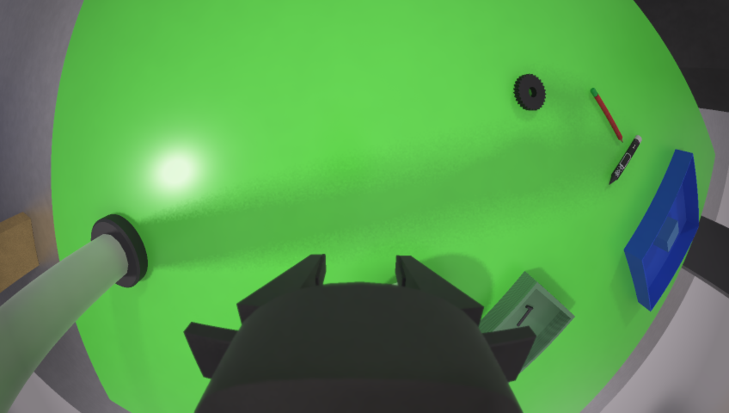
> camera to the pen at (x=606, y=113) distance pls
Estimated at 229 millimeters.
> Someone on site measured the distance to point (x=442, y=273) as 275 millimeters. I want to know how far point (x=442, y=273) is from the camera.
That's given as 275 millimeters.
